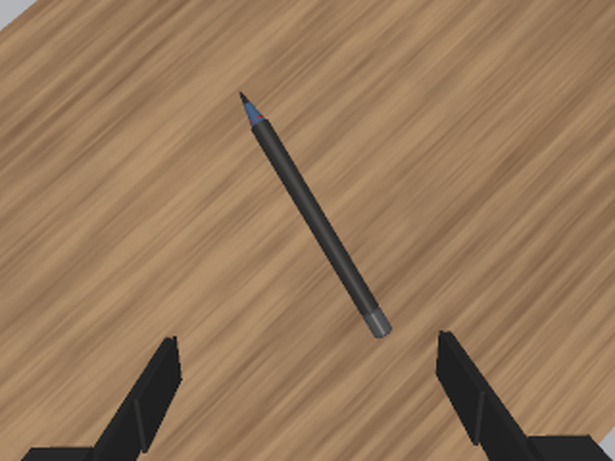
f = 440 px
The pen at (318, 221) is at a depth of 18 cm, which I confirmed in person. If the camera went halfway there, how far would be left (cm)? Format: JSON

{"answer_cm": 9}

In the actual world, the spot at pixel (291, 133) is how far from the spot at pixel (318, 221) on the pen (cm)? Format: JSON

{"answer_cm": 4.1}

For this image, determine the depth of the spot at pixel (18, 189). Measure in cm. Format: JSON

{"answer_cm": 17.9}

